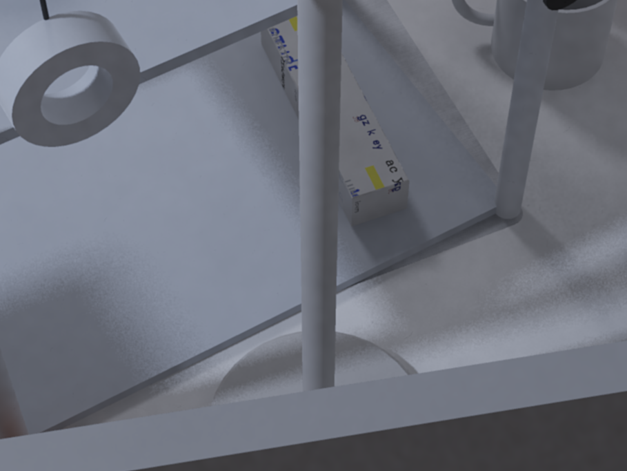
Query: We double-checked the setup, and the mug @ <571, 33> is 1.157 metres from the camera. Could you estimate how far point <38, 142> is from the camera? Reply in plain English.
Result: The camera is 0.631 metres from point <38, 142>.
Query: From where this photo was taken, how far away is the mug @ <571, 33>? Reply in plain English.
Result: 1.157 metres from the camera.
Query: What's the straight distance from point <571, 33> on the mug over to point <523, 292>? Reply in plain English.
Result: Straight line: 0.205 metres.
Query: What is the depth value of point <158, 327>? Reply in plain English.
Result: Depth: 1.076 metres.
